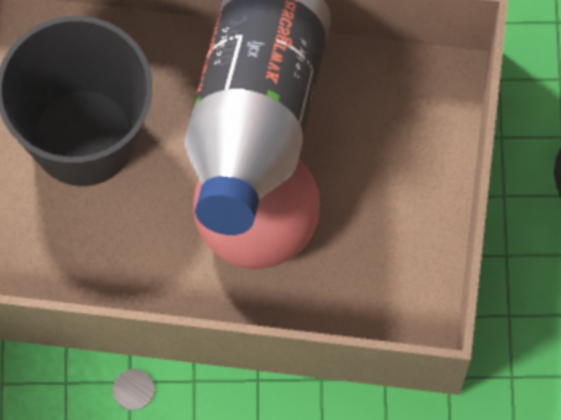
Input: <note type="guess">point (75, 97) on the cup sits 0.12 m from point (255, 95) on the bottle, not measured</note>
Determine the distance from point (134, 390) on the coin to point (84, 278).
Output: 0.07 m.
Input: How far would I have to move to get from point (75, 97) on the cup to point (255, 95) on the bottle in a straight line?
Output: 0.16 m.
